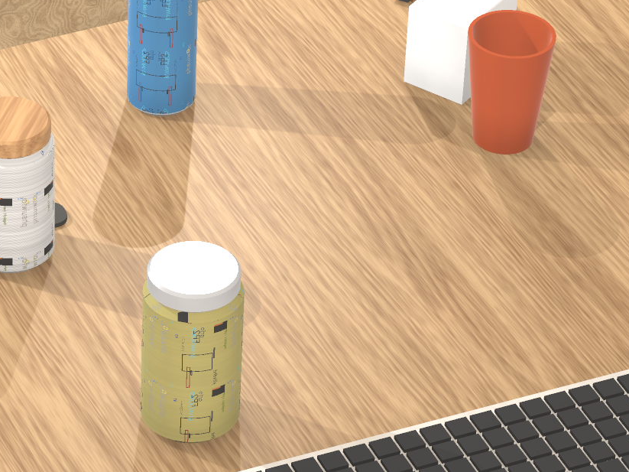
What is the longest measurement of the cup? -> 0.11 m
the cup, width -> 0.06 m
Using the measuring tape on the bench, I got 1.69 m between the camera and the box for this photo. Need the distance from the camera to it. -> 1.69 m
